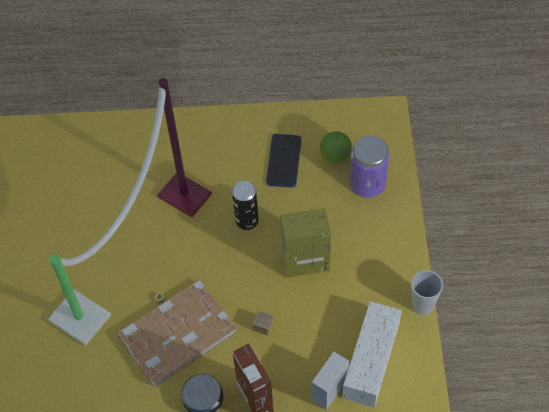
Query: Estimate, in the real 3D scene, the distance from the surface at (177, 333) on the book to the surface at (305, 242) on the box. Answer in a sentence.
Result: They're about 1.1 feet apart.
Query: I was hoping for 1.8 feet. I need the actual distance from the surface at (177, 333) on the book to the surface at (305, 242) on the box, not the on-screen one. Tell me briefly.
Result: Around 1.1 feet.
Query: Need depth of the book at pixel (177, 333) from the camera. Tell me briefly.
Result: About 7.3 feet from the camera.
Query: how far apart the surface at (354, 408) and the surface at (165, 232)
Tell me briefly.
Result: Somewhere around 2 feet.
